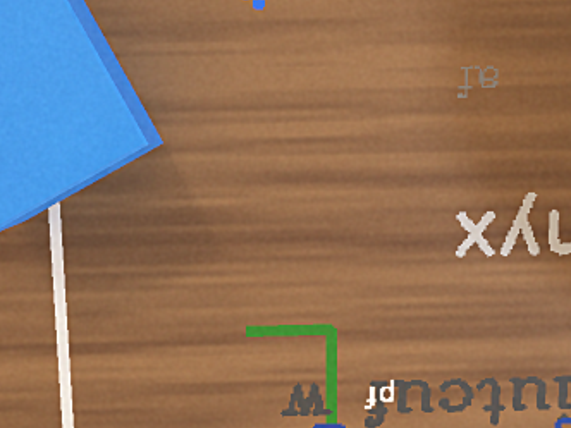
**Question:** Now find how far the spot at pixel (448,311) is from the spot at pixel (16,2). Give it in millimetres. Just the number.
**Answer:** 150

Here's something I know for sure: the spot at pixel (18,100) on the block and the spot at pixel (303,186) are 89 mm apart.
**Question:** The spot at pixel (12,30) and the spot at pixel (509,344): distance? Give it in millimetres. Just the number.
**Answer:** 169

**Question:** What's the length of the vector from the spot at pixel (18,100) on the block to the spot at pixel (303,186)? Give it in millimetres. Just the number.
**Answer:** 89

